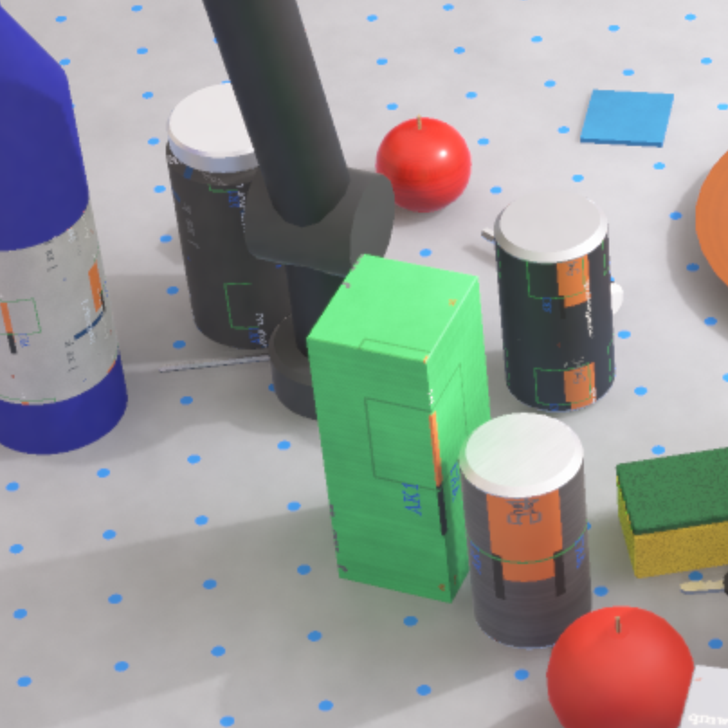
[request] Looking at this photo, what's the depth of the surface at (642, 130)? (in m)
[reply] about 2.05 m
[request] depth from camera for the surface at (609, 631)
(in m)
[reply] about 1.61 m
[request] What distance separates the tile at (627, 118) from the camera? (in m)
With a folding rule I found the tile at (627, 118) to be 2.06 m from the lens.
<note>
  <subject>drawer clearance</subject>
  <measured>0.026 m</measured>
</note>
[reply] 2.06 m
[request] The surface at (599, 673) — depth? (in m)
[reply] about 1.59 m
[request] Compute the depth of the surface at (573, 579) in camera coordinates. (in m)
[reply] about 1.68 m
